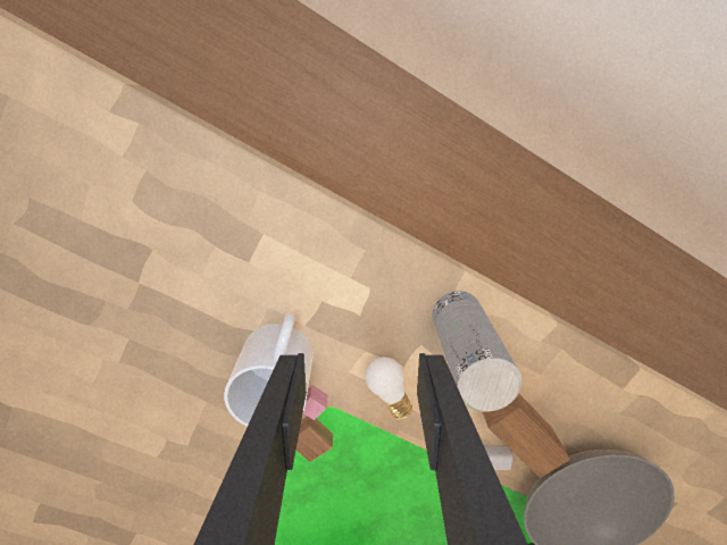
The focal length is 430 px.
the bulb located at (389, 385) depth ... 45.9 cm
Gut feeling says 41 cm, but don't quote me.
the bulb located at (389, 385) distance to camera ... 45.9 cm
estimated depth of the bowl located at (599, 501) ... 58.6 cm
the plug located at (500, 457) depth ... 53.1 cm
